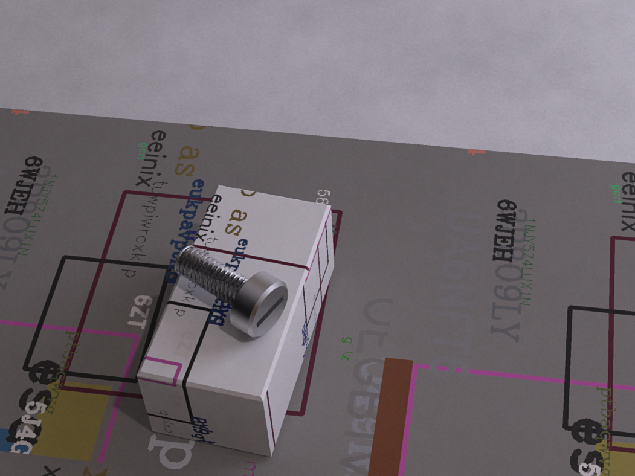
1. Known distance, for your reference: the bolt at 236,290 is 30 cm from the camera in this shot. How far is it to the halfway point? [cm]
15 cm
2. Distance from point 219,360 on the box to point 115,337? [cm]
About 5 cm
